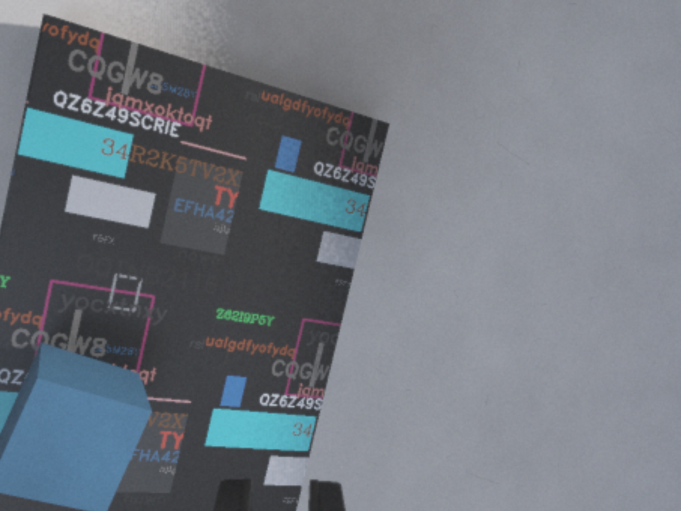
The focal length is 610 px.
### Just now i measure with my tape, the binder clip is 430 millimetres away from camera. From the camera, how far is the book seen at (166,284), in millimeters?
236

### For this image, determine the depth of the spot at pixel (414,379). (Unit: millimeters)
326

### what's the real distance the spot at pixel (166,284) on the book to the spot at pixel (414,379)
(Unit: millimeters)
151

